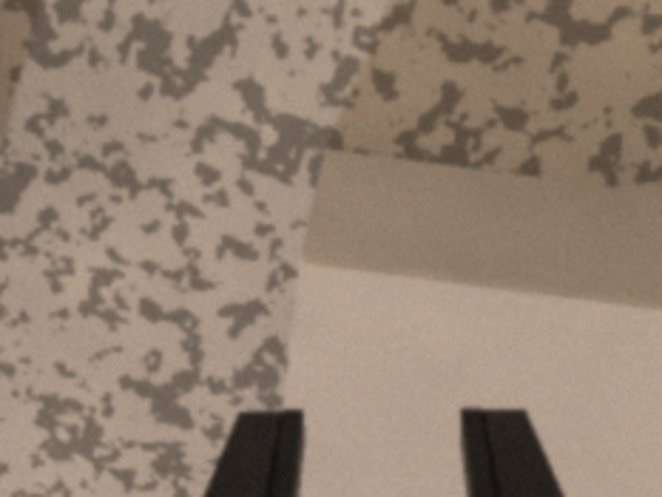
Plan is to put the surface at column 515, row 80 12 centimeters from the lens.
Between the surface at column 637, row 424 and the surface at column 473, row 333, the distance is 2.6 centimeters.
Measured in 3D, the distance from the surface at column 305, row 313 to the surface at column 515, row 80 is 5.5 centimeters.
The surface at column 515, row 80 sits 15.8 centimeters from the camera.
